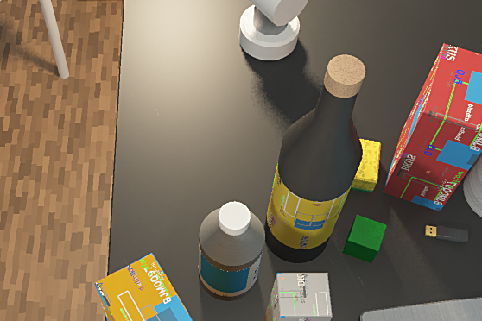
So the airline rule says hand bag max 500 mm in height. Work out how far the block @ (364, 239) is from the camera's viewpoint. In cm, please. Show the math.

Physical span ~ 3.6 cm
Edges: (349, 233), (380, 244)
Span in the image = sqrt((380 - 349)**2 + (244 - 233)**2) = 33 px
Focal length ~ 680 px
Depth = focal length * physical span / span in the image = 680 * 3.6 / 33 = 74.2 cm
